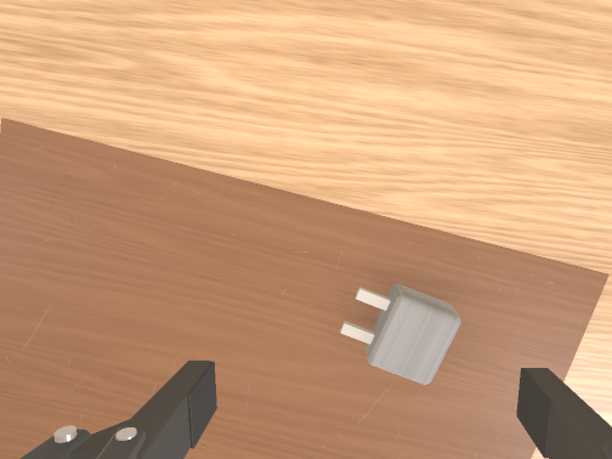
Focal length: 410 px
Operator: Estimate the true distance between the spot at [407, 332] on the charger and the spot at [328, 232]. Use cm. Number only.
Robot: 7
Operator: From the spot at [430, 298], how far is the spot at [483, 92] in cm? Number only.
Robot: 11.4
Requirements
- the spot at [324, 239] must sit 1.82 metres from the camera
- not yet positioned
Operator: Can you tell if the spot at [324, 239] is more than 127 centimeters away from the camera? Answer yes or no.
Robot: no
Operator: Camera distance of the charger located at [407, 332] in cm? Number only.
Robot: 21.5
